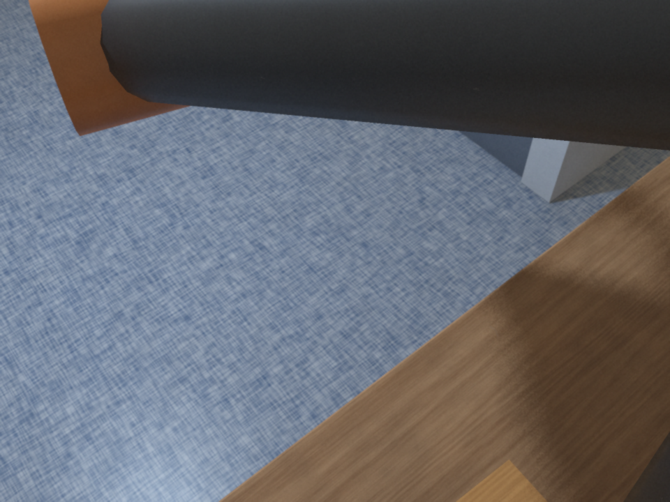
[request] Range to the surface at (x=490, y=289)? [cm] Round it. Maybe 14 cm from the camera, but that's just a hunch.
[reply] 154 cm
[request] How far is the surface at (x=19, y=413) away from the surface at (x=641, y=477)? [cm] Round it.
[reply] 134 cm
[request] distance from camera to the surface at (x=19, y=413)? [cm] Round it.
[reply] 138 cm
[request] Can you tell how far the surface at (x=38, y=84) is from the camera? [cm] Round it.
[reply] 198 cm
